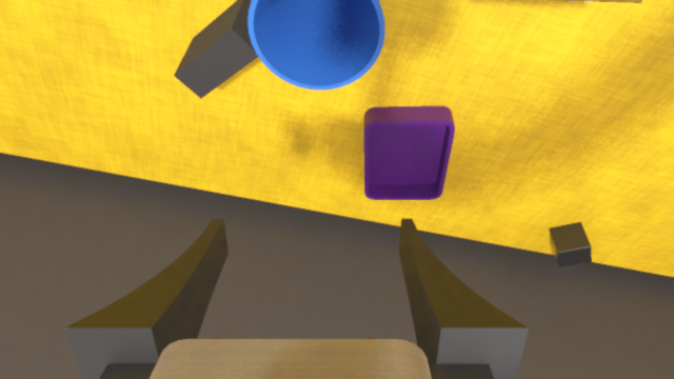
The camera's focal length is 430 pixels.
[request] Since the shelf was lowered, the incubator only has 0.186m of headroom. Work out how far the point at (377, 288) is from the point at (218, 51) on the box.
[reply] 0.342m
